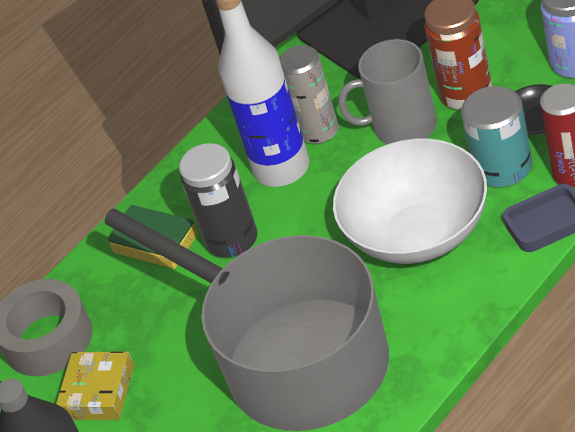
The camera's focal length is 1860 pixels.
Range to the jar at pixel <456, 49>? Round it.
8 feet

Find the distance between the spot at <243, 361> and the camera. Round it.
7 feet

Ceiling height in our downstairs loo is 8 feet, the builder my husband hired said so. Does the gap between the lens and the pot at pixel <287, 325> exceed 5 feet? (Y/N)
Y

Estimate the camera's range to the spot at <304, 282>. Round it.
7 feet

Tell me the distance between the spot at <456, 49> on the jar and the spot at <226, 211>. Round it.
1 foot

